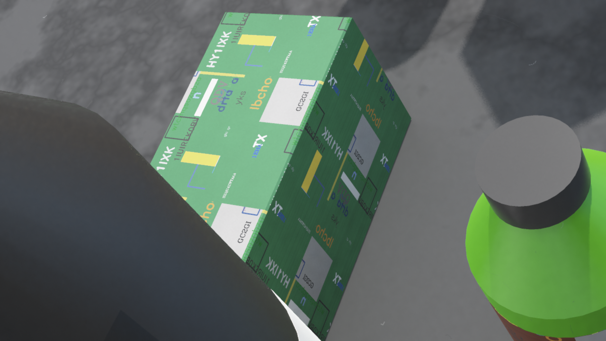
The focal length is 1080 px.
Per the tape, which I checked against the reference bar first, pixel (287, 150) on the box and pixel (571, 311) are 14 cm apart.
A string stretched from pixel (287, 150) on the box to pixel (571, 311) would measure 14 cm.
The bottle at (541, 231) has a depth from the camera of 30.2 cm.
